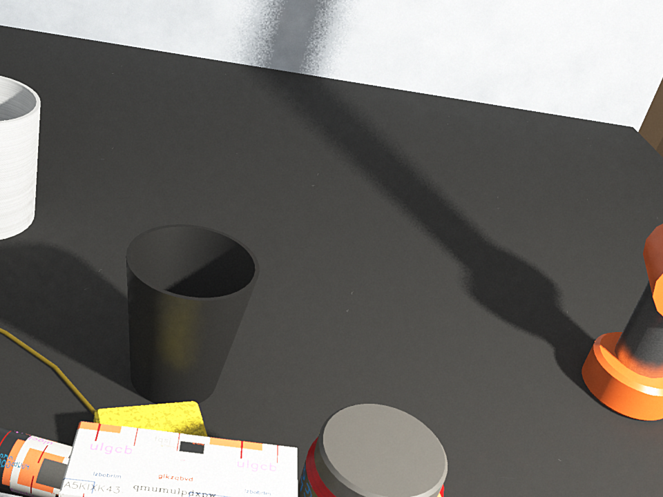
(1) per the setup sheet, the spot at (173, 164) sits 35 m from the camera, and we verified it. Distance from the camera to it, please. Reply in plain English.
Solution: That 35 m doesn't fit this picture. I'd estimate 35.2 inches.
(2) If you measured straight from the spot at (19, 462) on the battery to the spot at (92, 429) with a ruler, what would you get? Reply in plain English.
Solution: About 7.1 inches, straight-line.
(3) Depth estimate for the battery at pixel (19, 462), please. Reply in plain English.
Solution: That's 19.9 inches.
